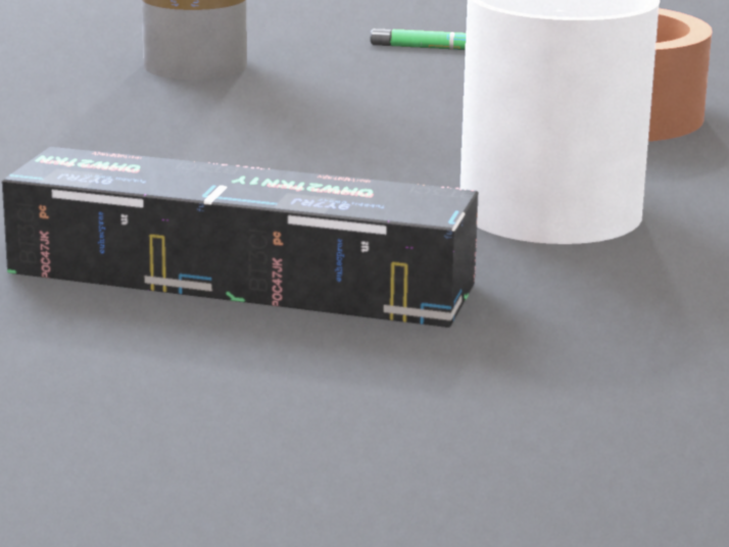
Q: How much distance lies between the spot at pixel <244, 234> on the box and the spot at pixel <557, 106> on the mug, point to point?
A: 148 mm
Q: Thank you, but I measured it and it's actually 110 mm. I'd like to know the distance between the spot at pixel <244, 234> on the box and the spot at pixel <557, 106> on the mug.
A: 110 mm
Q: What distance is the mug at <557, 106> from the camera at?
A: 541 mm
